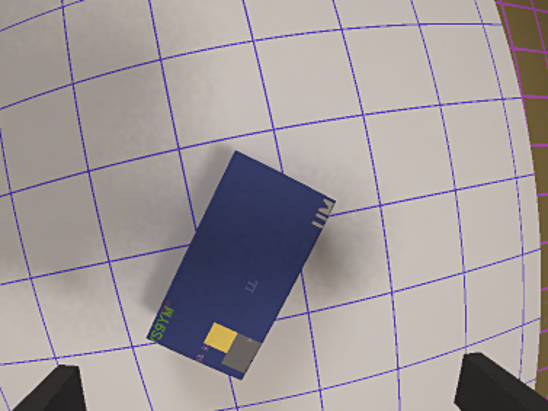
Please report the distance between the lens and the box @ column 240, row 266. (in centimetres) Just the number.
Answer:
13.7
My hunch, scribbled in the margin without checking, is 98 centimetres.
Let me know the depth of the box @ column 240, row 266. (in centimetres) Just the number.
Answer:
13.7
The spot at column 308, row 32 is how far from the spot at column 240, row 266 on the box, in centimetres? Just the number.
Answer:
10.3
